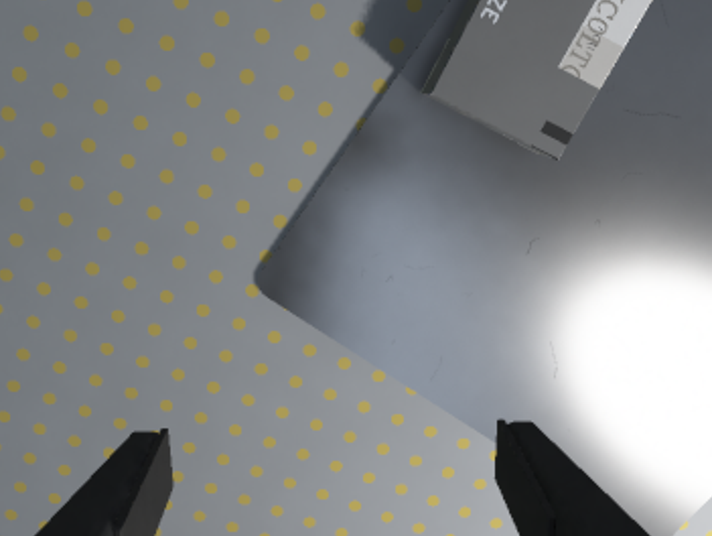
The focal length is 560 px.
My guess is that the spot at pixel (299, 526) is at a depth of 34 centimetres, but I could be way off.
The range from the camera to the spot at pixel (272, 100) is 28.5 centimetres.
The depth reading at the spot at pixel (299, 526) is 37.2 centimetres.
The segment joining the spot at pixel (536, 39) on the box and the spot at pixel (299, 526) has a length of 31.5 centimetres.
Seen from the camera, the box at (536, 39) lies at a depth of 25.2 centimetres.
